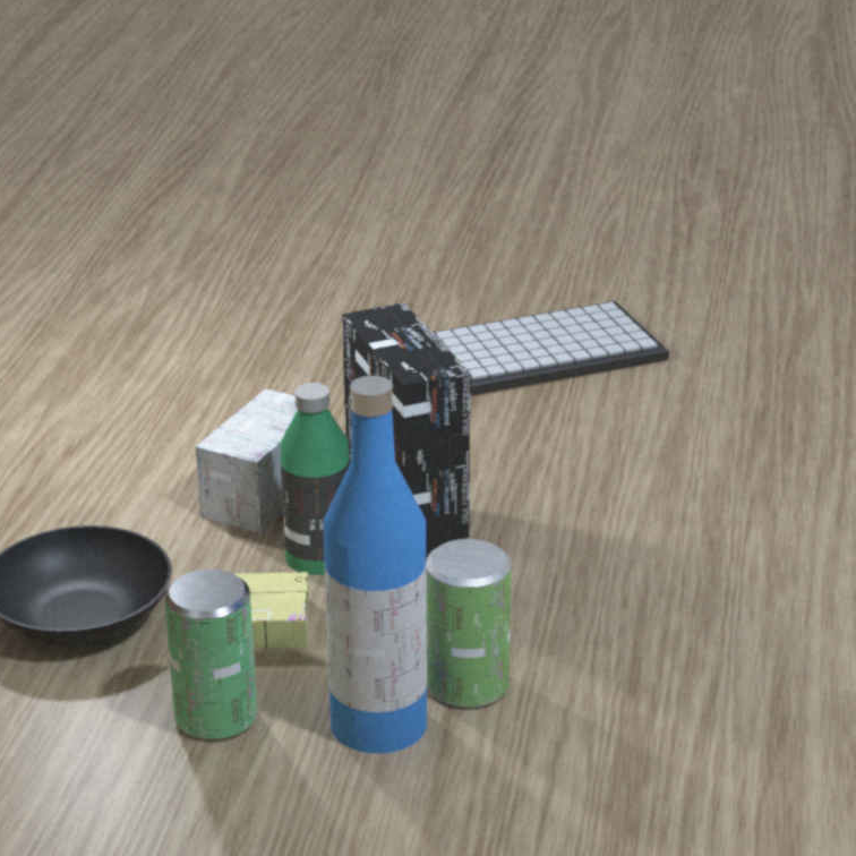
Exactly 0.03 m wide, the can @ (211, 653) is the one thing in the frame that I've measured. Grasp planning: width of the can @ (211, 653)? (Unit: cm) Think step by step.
Actual size = 3.0 cm (your figure)
Answer: 3.0 cm
